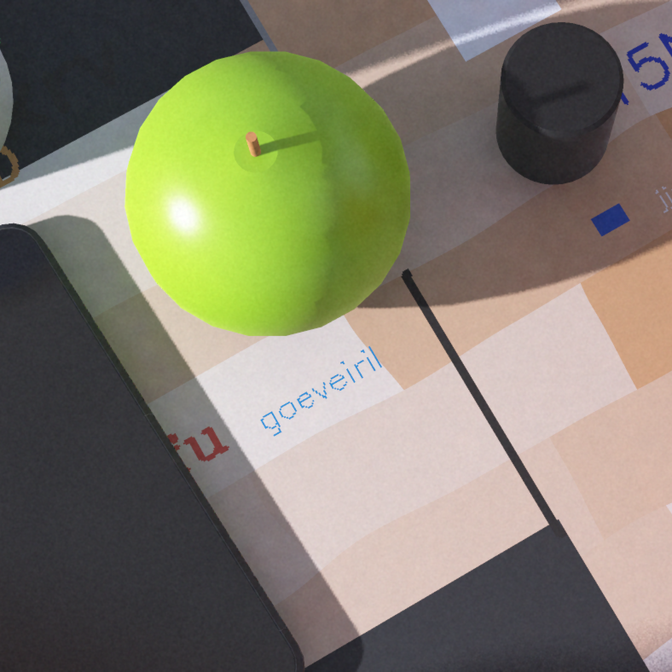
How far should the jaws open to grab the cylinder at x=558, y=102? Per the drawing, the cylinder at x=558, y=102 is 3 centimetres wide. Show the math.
Actual span ≈ 3.0 cm (your figure)
Answer: 3.0 cm
